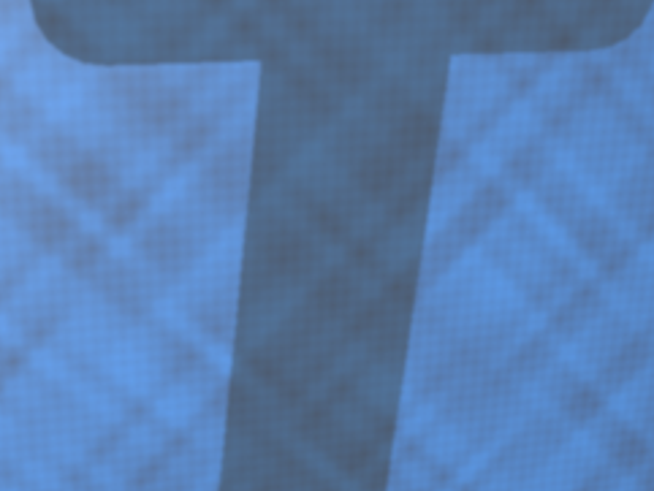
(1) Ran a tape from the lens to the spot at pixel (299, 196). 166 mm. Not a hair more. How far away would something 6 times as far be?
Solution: 996 mm
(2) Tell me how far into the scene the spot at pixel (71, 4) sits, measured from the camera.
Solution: 150 mm
